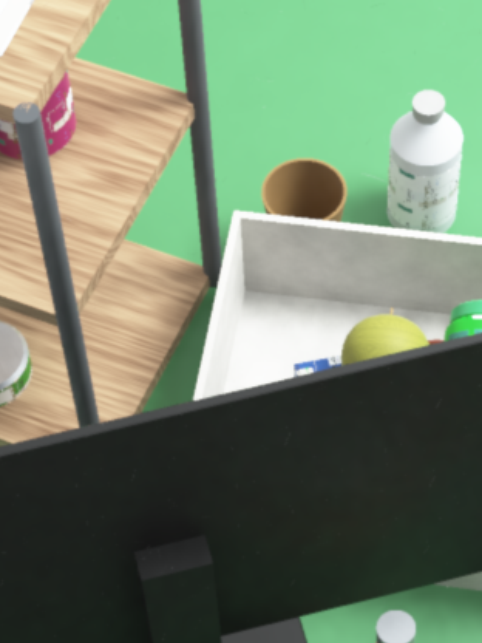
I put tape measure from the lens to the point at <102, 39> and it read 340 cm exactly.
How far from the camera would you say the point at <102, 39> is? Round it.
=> 340 cm
